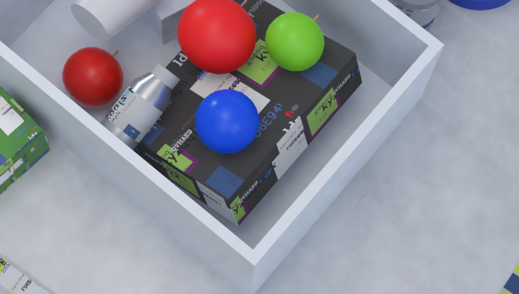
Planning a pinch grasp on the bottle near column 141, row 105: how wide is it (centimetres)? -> 4
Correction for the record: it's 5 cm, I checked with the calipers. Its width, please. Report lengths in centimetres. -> 5
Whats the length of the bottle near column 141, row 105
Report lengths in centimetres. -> 10
